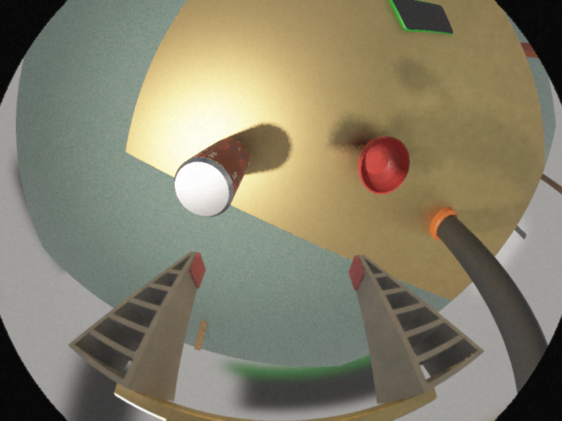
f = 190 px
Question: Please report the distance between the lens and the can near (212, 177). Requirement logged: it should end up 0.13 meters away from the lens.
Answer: Approx. 0.163 meters.

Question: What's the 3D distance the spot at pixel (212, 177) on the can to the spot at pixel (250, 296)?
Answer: Approx. 1.875 meters.

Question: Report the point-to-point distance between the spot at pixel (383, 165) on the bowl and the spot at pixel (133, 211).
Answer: Approx. 1.738 meters.

